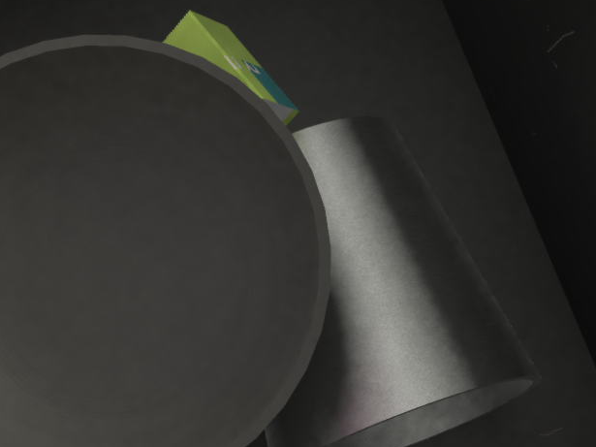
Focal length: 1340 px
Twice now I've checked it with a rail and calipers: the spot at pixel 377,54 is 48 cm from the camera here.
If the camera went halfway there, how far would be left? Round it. 24 cm
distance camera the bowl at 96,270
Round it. approximately 38 cm
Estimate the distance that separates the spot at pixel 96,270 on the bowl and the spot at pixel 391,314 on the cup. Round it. approximately 8 cm
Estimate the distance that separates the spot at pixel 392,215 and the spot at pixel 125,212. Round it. approximately 8 cm
